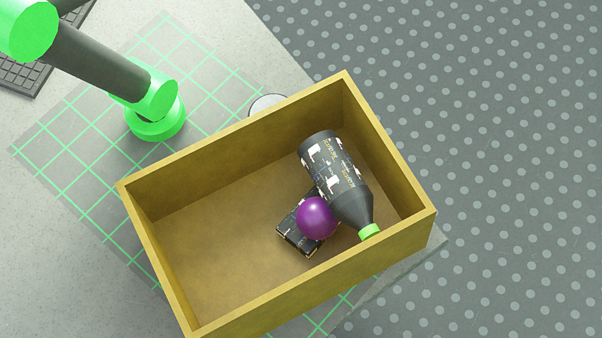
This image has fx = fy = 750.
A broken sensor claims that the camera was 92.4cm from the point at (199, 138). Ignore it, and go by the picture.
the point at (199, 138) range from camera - 129.2cm
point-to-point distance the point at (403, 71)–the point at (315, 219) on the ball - 121.8cm
